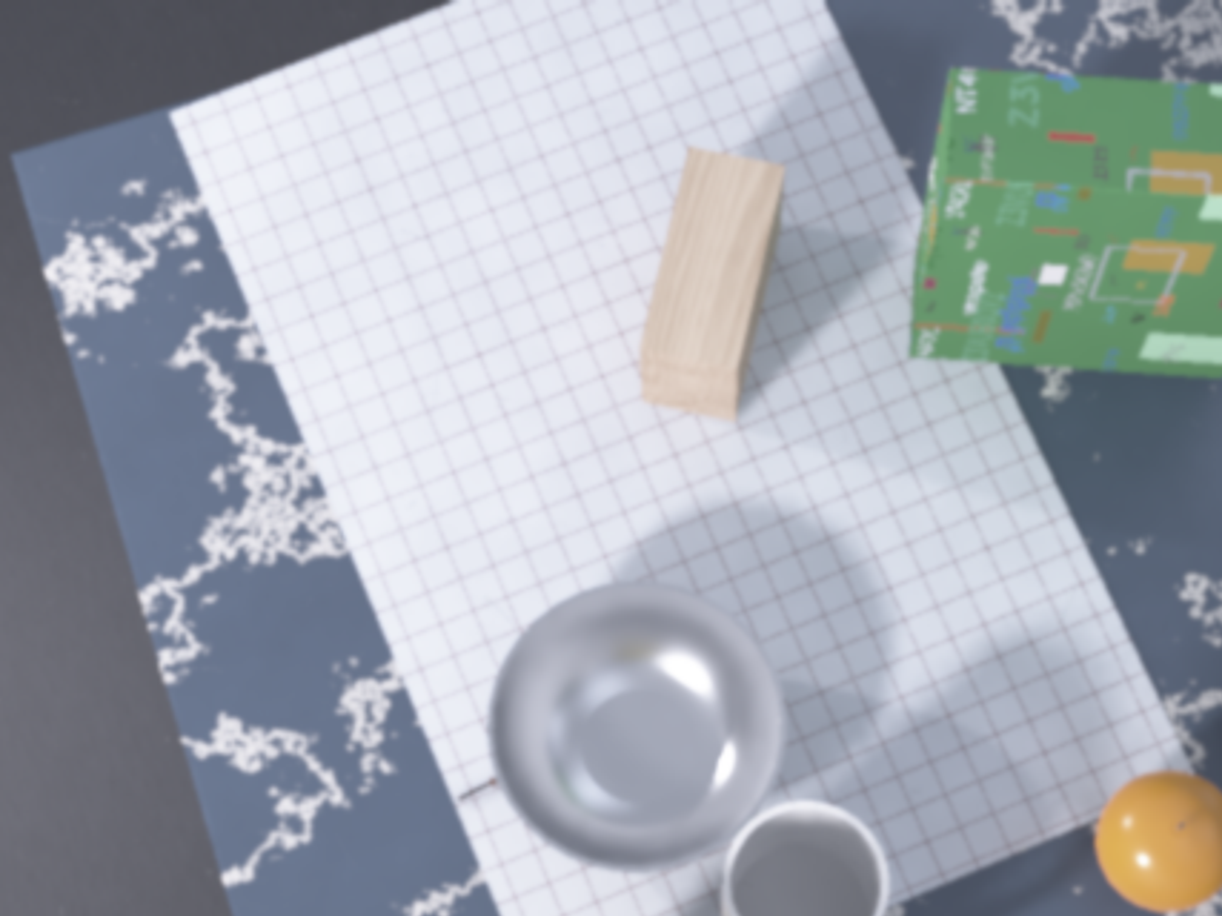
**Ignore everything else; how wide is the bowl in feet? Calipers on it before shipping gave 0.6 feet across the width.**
0.6 feet.

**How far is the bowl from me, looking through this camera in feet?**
About 5.8 feet.

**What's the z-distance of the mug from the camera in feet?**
About 5.7 feet.

